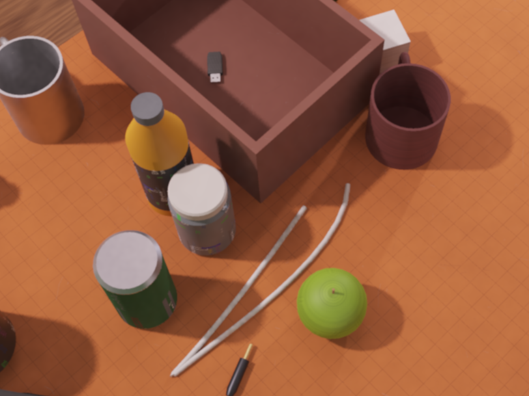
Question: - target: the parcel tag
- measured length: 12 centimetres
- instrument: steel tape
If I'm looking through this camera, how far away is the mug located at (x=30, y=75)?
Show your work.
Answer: Physical size: about 12.8 cm
Endpoints: (11, 40), (62, 141)
Apparent size = sqrt((62 - 11)^2 + (141 - 40)^2) = 113 px
Focal length: about 830 px
Distance = focal length * physical size / apparent size = 830 * 12.8 / 113 = 94.0 cm
